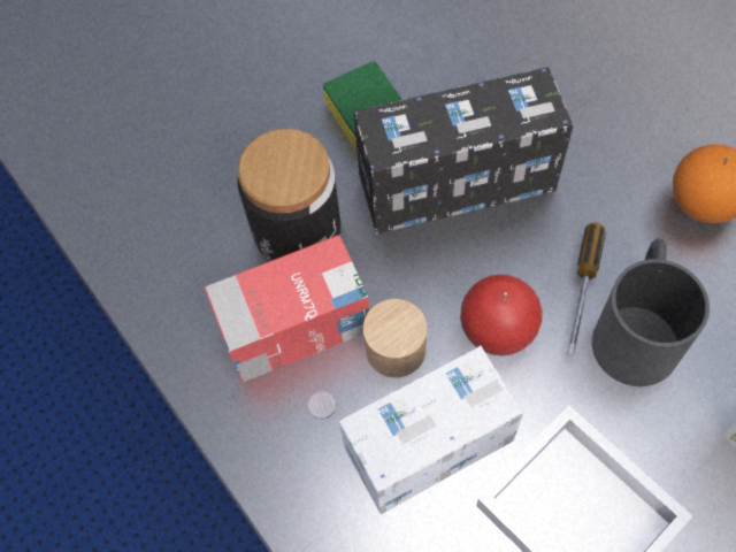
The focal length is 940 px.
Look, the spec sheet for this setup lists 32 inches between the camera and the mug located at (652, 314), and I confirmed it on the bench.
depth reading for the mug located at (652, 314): 32 inches
